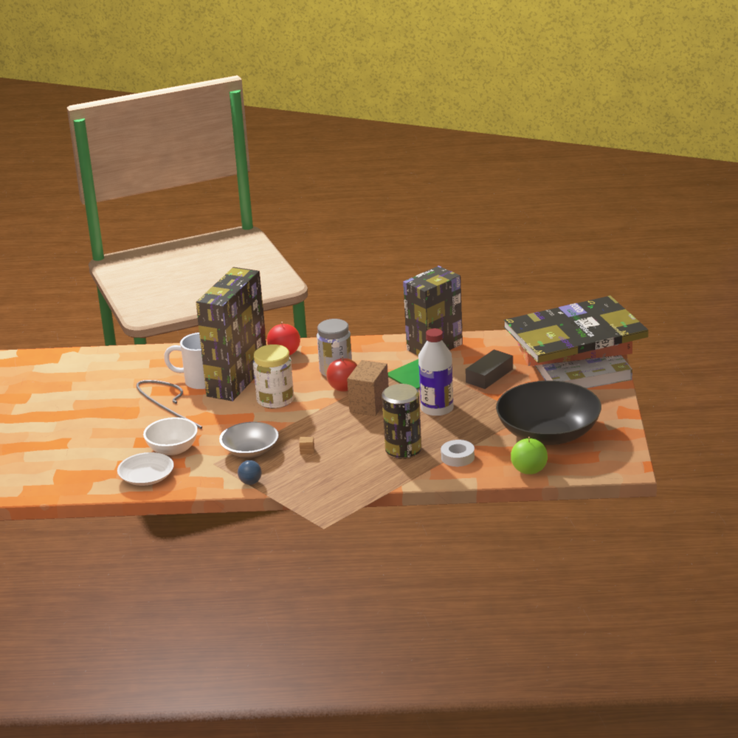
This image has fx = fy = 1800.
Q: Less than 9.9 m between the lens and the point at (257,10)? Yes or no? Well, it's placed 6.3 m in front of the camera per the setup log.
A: yes
